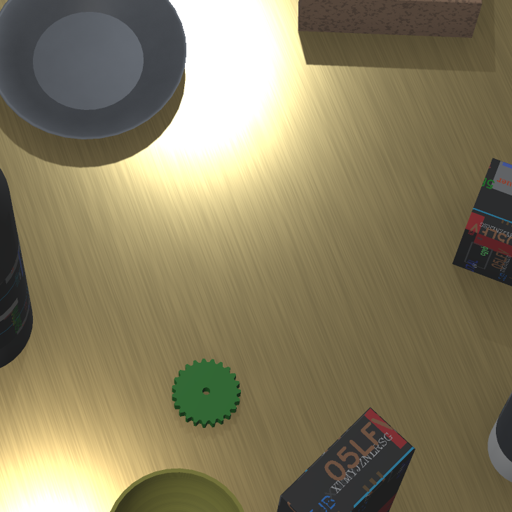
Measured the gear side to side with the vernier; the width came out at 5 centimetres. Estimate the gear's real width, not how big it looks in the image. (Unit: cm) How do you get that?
Real span ≈ 5.0 cm (from the question)
There's nothing to calculate: the width is 5.0 cm.
